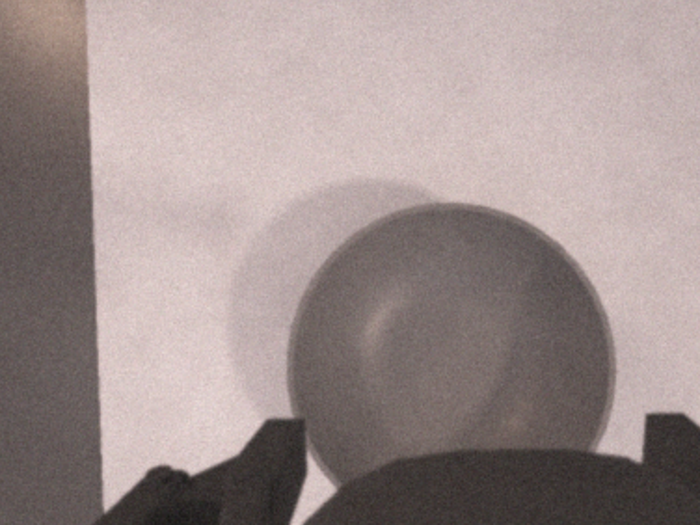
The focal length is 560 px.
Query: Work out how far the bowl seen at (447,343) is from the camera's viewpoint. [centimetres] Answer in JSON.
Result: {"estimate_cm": 28.4}
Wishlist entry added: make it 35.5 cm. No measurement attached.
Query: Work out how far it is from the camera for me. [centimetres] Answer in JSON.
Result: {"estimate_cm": 28.4}
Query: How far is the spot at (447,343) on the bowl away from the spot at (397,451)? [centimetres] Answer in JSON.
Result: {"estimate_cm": 5.8}
